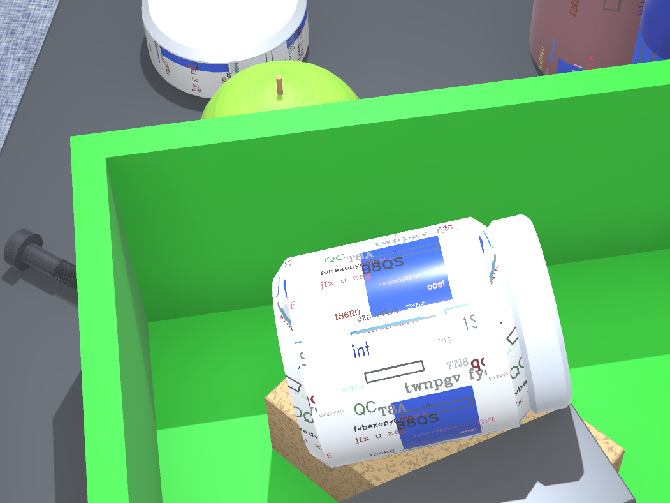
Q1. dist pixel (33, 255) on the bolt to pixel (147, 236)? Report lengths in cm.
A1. 8.7

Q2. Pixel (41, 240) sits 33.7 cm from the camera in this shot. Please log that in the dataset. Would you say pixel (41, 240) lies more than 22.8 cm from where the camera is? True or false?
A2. True

